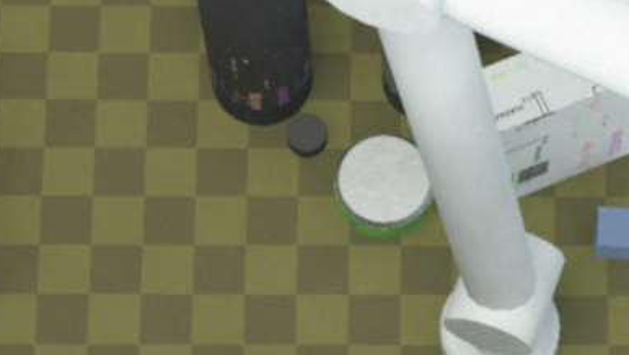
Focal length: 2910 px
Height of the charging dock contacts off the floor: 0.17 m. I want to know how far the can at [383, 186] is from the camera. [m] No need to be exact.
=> 2.5
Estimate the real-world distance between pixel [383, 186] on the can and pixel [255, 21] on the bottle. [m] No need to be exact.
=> 0.2
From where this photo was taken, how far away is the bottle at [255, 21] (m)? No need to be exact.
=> 2.3
